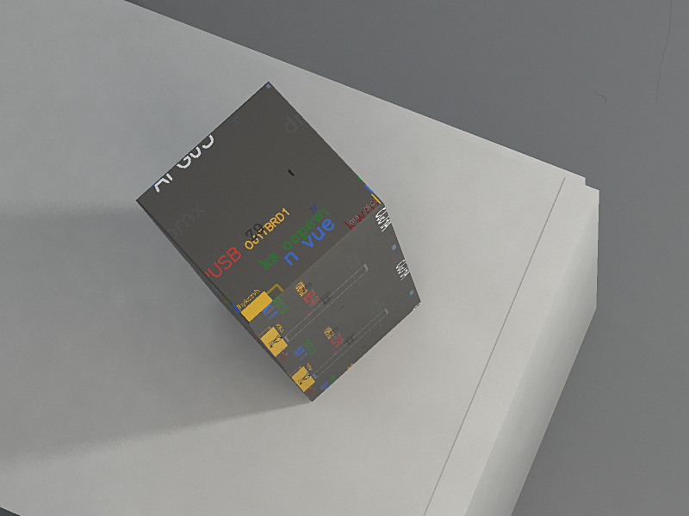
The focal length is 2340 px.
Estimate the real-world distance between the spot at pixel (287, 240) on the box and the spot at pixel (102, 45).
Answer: About 11.4 inches
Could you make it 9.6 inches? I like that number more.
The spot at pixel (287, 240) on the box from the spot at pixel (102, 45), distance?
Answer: About 11.4 inches
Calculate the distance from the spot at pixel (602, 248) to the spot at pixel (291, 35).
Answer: About 9.5 inches
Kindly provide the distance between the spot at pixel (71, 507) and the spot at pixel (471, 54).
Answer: About 18.9 inches
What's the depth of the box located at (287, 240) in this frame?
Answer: About 36.1 inches
